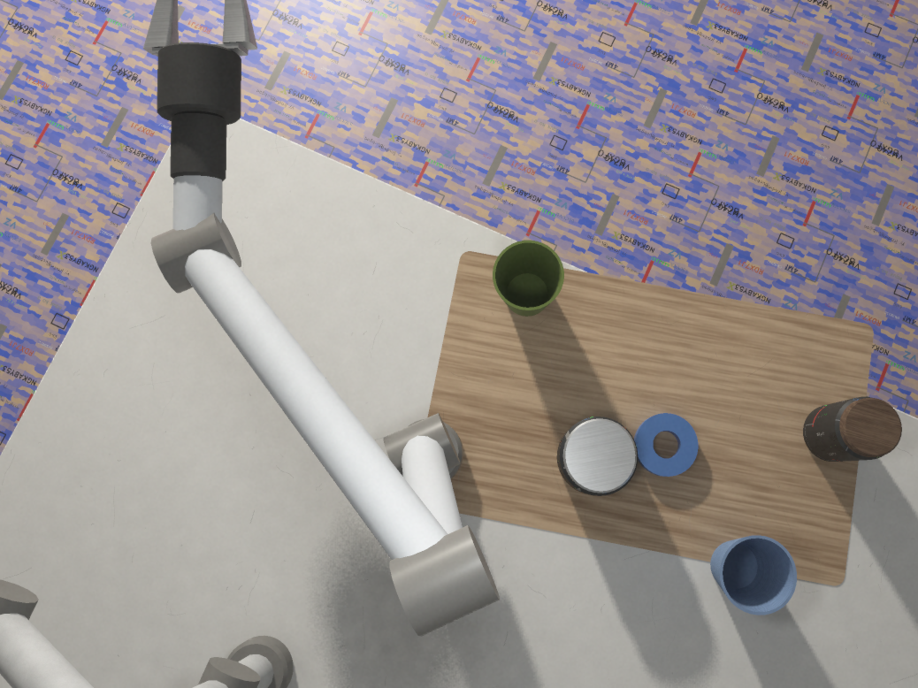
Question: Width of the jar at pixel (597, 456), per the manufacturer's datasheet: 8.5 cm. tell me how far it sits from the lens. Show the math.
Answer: True size: about 8.5 cm (given)
Edges: (557, 456), (637, 456)
Apparent size = 637 - 557 = 80 px
Focal length: about 980 px
Depth = focal length * true size / apparent size = 980 * 8.5 / 80 = 104.1 cm
